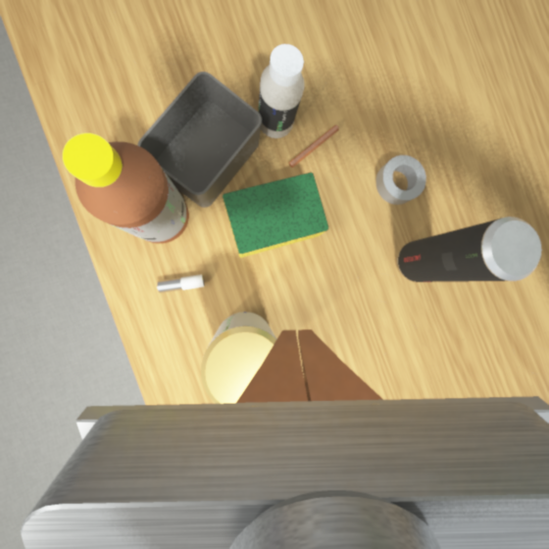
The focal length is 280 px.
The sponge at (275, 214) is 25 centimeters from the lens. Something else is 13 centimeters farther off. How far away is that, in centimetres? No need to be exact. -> 38 centimeters
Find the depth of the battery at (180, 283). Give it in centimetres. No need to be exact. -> 26 centimeters
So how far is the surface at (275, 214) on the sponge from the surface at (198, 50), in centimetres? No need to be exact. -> 19 centimeters
